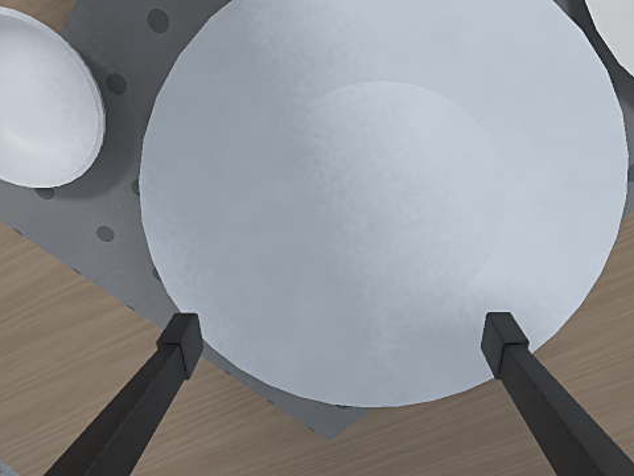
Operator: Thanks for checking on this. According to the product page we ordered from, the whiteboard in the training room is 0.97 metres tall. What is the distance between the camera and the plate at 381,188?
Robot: 0.231 metres.
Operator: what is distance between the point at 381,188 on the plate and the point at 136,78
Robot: 0.143 metres.
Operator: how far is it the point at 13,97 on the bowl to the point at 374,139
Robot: 0.192 metres.
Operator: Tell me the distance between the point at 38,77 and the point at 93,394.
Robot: 0.222 metres.
